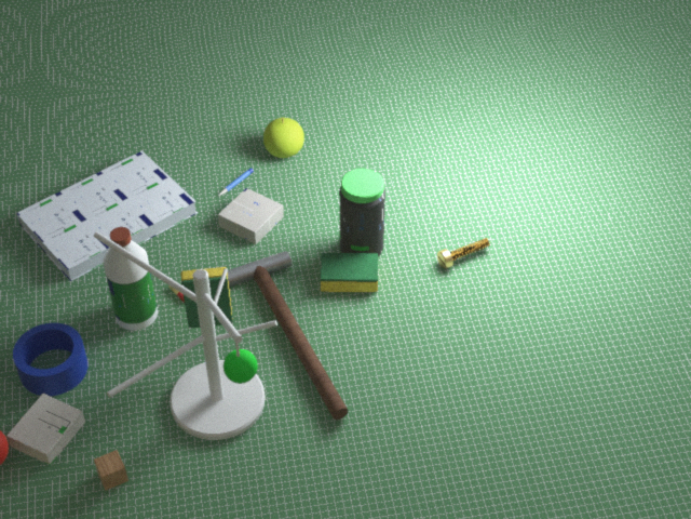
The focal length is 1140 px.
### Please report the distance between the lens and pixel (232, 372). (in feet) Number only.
4.6

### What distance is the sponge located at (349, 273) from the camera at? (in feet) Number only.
5.9

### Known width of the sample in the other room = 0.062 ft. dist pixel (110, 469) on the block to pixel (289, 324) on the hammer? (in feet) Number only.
1.2

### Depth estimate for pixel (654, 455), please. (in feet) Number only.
5.3

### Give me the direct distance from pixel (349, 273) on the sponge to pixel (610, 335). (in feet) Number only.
1.4

